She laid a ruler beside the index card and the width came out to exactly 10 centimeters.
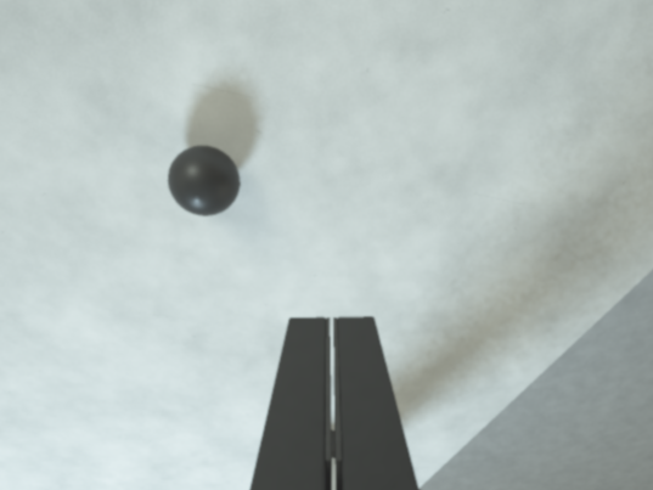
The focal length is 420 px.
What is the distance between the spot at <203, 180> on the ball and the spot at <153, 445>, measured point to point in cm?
33.6
